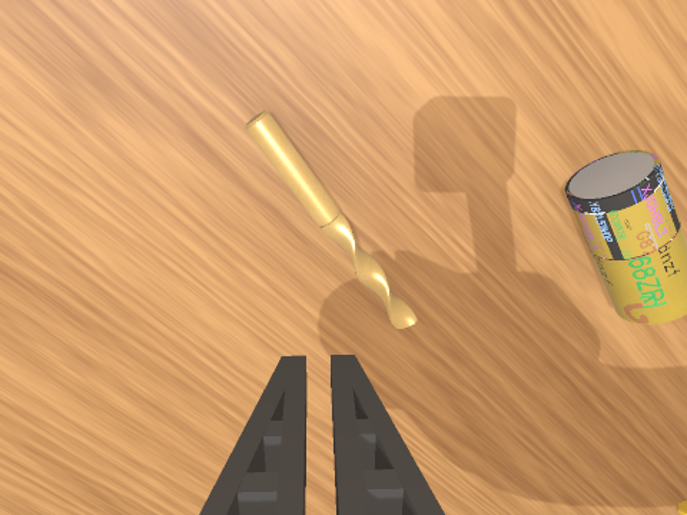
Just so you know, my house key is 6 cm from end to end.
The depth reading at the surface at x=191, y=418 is 26.6 cm.
